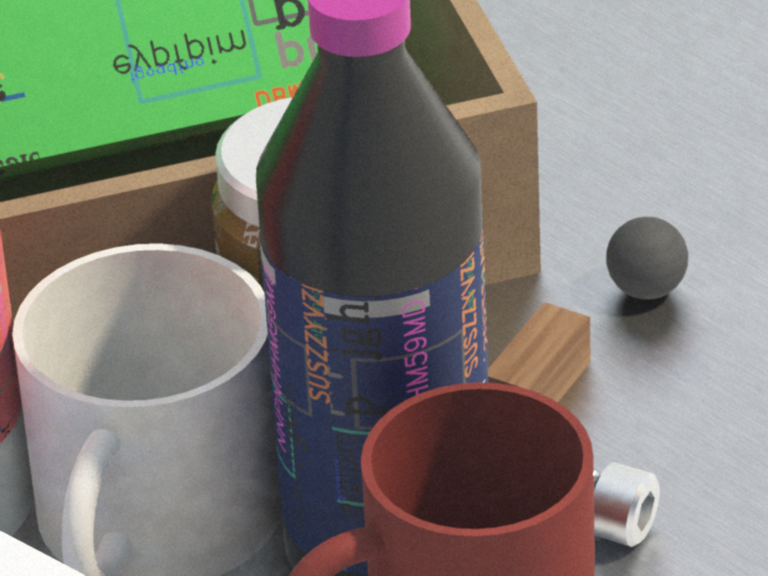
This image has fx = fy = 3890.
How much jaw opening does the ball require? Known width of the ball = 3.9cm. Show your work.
True size = 3.9 cm (as stated)
So the width is 3.9 cm.
